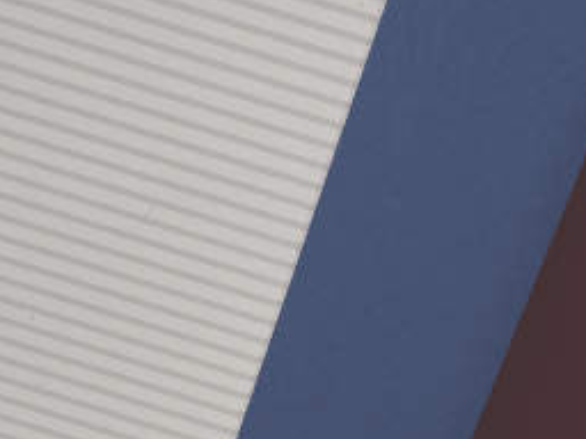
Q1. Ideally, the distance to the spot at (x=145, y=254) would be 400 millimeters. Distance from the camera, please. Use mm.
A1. 406 millimeters

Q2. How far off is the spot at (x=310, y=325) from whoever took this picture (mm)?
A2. 1175 millimeters

